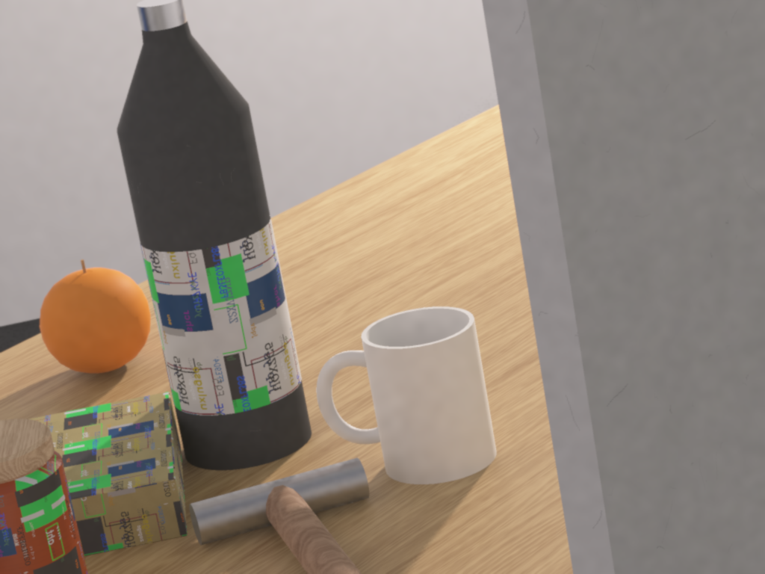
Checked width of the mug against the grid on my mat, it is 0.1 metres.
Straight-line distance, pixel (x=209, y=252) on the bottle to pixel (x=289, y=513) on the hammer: 0.2 metres.
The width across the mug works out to 0.1 metres.
